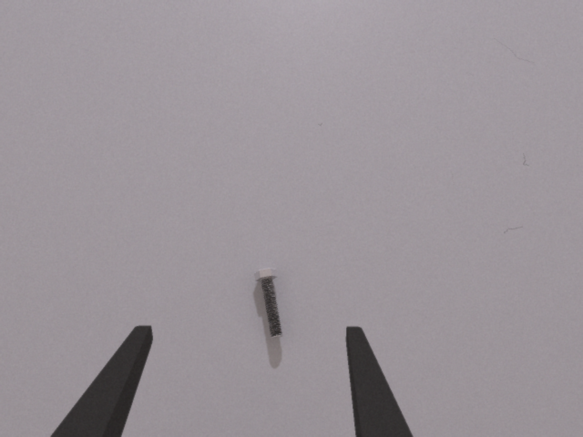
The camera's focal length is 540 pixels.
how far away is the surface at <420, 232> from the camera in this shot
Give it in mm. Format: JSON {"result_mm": 272}
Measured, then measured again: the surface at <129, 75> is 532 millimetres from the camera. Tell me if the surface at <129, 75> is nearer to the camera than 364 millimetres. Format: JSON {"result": false}
